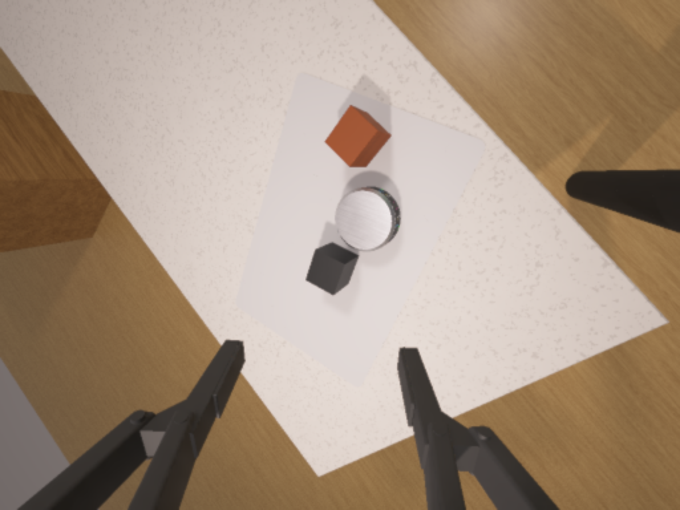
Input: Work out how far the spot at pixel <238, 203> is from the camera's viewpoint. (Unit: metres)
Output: Around 0.549 metres.
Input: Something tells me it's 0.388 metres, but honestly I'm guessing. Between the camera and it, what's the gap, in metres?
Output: Around 0.549 metres.
